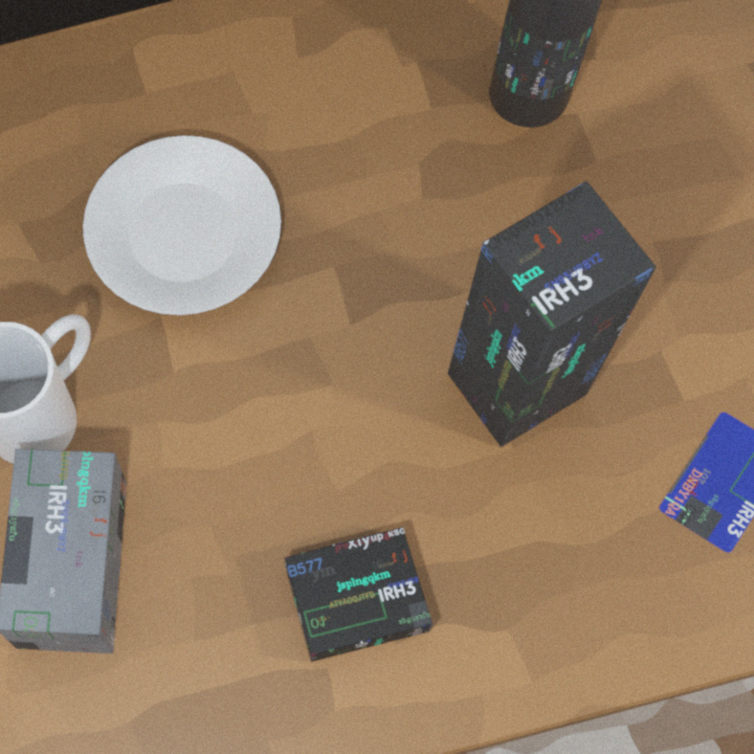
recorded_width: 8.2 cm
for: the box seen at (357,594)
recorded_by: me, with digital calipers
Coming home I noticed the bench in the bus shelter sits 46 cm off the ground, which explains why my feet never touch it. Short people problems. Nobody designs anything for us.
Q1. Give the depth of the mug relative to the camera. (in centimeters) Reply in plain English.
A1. The depth is 105 cm.

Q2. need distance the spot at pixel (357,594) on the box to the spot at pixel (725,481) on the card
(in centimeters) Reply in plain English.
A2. 26.5 cm

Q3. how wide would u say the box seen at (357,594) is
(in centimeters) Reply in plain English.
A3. You said it's 8.2 cm.

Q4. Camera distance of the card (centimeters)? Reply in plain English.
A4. The camera is 99.4 cm from the card.

